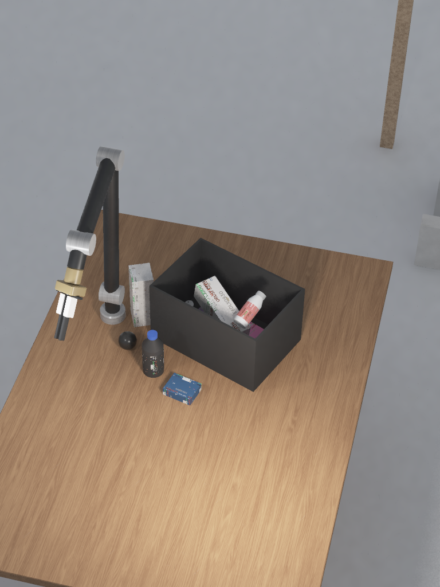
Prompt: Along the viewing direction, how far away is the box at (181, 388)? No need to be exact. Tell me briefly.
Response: About 3.9 m.

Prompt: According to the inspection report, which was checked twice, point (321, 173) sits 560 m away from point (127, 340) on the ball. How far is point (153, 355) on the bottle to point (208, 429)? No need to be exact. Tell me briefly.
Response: 0.3 m

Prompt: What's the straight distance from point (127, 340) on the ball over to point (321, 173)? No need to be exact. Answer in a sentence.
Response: It looks closer to 2 m, so I'd double-check that 560 m.

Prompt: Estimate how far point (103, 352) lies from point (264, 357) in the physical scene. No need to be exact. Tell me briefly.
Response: Around 0.5 m, point to point.

